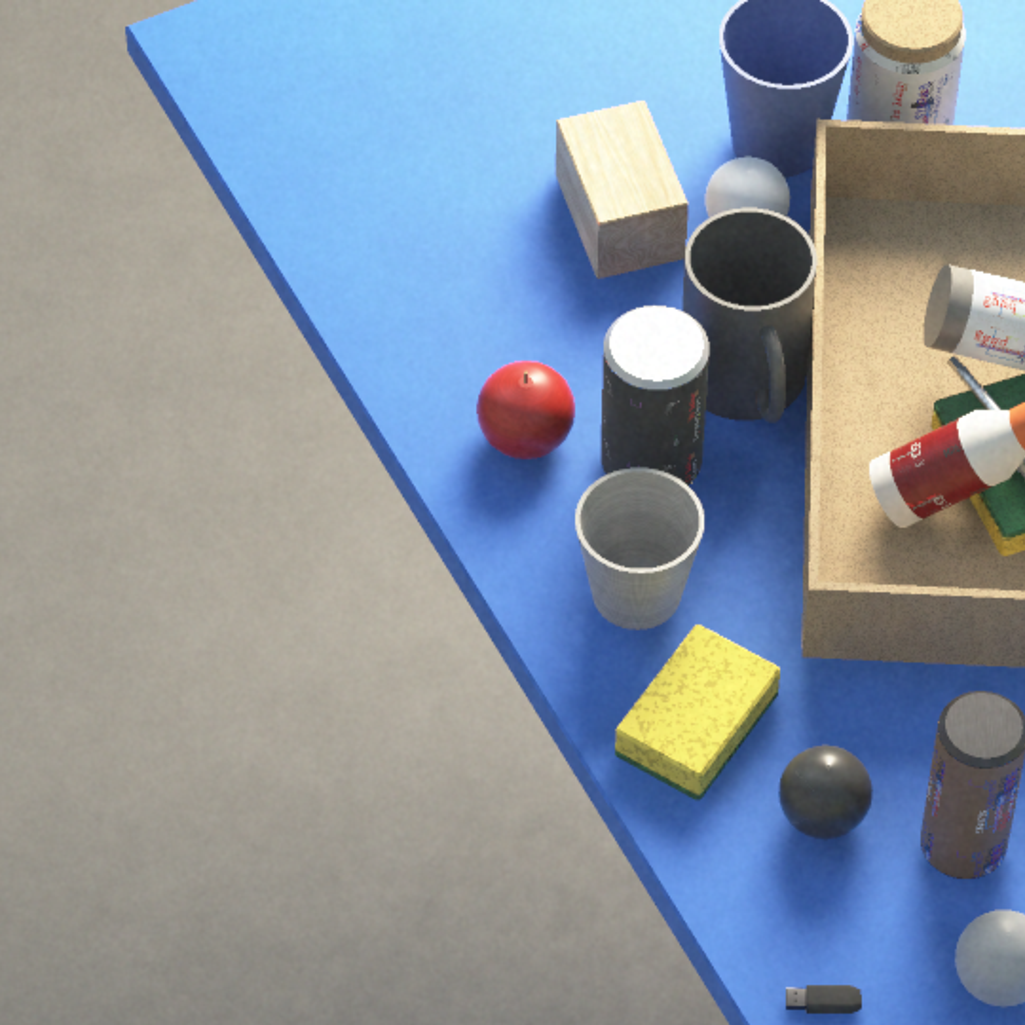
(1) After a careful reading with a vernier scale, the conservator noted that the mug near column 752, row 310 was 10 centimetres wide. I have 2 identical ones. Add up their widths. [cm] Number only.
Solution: 20
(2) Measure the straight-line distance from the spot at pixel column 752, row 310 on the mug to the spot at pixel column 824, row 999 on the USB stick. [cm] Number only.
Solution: 54
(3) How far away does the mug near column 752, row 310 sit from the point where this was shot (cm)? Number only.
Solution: 307
